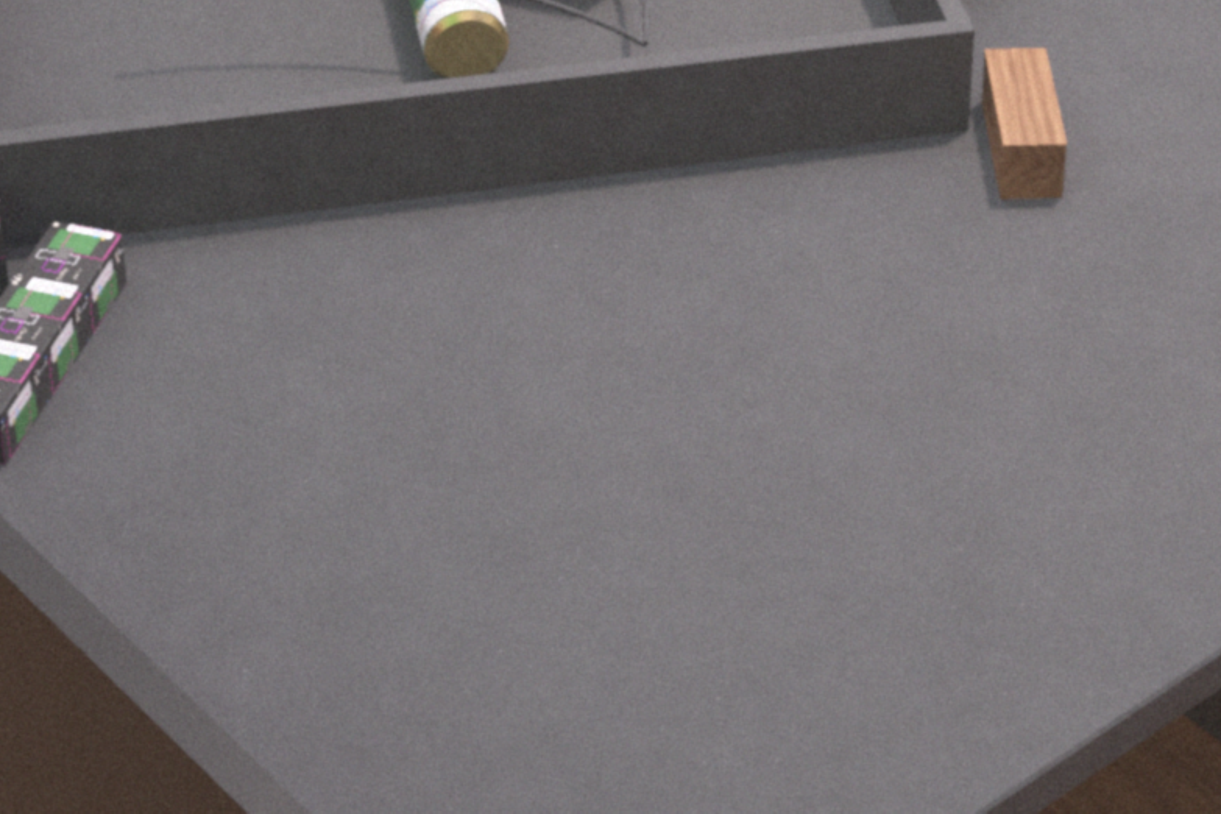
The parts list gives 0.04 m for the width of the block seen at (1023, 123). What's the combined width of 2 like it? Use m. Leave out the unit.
0.08

